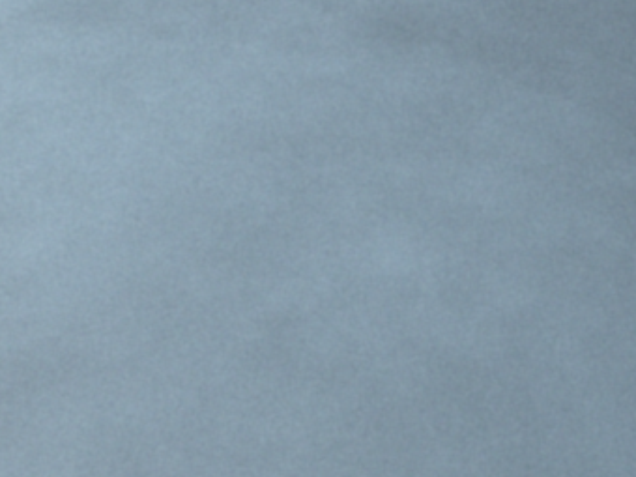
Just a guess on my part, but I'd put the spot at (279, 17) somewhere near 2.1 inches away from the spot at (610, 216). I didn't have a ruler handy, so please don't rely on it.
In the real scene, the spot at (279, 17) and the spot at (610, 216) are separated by 7.4 inches, point to point.
